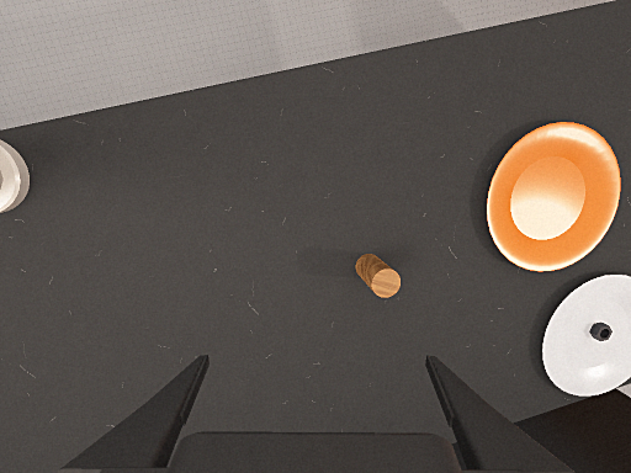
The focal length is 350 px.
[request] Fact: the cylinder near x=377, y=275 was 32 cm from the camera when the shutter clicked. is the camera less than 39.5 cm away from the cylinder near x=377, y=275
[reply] yes
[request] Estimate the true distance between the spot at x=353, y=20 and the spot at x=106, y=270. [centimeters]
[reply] 82.6 cm
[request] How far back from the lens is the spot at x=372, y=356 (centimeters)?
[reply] 40 cm
